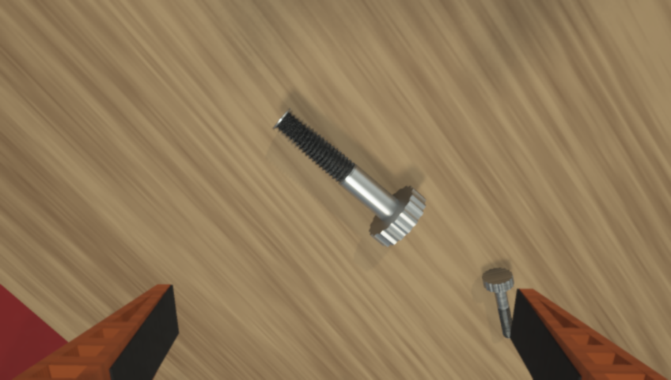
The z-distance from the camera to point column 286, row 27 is 24.7 cm.
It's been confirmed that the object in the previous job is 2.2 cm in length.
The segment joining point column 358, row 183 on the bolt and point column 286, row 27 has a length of 9.7 cm.
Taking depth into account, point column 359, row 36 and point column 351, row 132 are 5.5 cm apart.
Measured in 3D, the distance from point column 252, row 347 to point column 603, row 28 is 30.6 cm.
